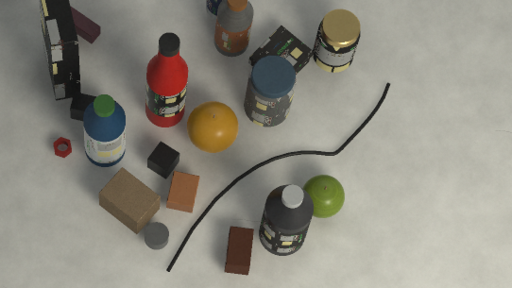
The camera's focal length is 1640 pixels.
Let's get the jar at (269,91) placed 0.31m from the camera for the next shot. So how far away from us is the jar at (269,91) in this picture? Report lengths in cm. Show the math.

True span ≈ 6.8 cm
Edge pixels: (246, 86), (292, 95)
Apparent span = sqrt((292 - 246)^2 + (95 - 86)^2) = 47 px
Distance from the camera = focal length * true span / apparent span = 1640 * 6.8 / 47 = 237.3 cm
